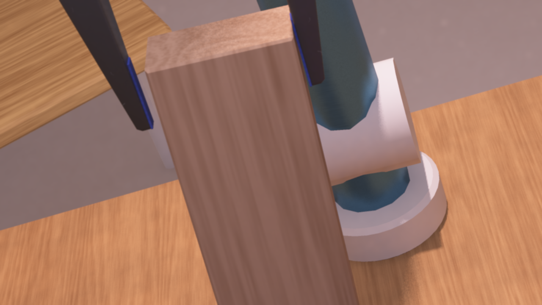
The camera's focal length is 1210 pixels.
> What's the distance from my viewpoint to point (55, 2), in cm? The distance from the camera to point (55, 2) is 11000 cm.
11000 cm can't be right. It looks like about 194.7 cm.
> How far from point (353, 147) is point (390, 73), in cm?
6 cm
